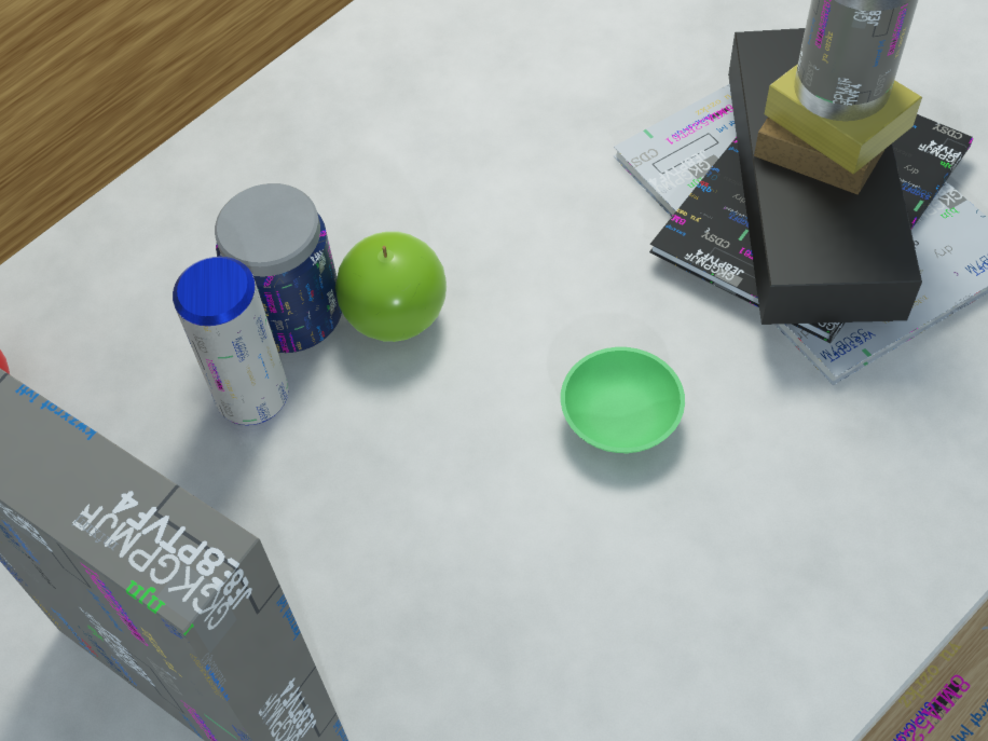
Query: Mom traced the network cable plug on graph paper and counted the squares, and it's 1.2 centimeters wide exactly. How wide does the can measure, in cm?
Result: 5.1 centimeters
